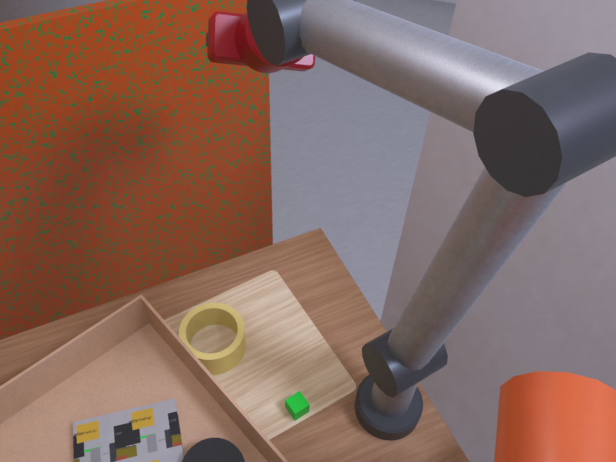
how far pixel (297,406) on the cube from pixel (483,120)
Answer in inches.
Around 21.7 in, point to point.
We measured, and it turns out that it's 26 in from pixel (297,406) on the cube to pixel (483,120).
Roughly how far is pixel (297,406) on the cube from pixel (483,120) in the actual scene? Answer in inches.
You said it's 26 in.
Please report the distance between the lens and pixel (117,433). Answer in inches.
The depth is 37.9 in.
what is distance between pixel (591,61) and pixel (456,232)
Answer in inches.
I get 7.8 in.
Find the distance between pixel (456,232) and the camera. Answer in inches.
23 in.
